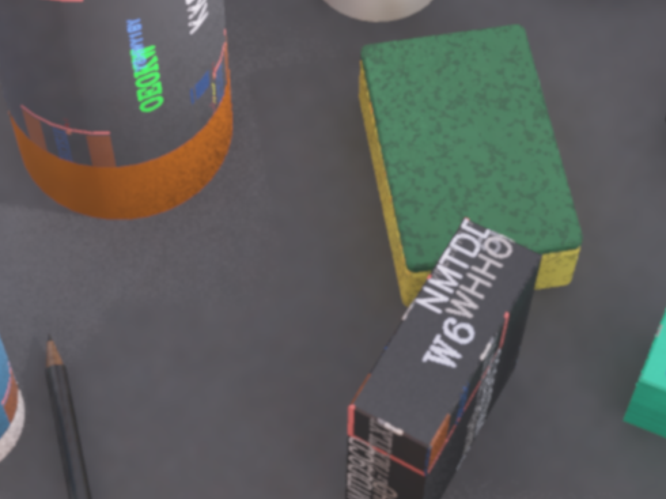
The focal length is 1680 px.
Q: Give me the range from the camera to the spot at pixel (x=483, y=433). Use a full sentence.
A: The spot at pixel (x=483, y=433) is at a depth of 62.3 centimeters.
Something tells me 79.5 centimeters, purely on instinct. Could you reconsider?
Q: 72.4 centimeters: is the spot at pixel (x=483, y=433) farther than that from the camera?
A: No
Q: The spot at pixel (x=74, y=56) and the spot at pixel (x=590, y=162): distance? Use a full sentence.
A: Measured in 3D, the distance from the spot at pixel (x=74, y=56) to the spot at pixel (x=590, y=162) is 22.4 centimeters.
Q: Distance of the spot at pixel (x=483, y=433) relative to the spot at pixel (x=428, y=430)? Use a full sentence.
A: The 3D distance between the spot at pixel (x=428, y=430) and the spot at pixel (x=483, y=433) comes to 9.9 centimeters.
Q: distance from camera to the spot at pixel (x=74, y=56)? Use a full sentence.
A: Seen from the camera, the spot at pixel (x=74, y=56) lies at a depth of 56.7 centimeters.
